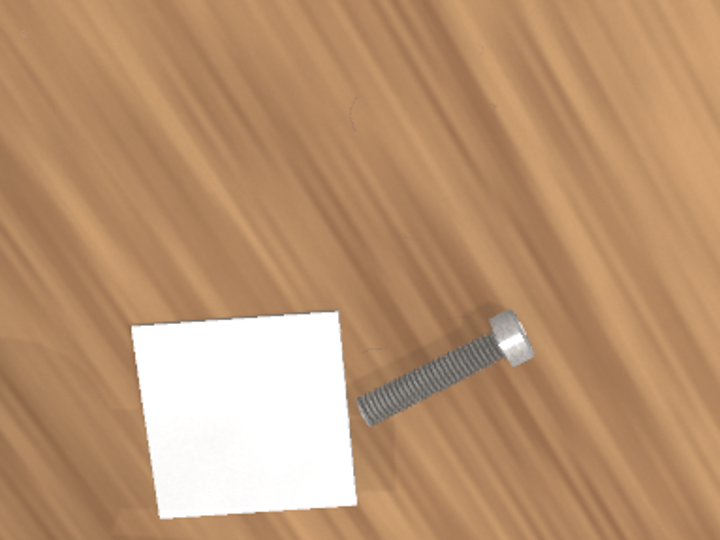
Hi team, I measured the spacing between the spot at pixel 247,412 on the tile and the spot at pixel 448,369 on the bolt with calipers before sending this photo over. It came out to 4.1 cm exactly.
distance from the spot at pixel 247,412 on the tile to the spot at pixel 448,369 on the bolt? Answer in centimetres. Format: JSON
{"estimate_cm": 4.1}

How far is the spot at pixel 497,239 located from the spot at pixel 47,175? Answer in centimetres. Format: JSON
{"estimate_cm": 8.5}

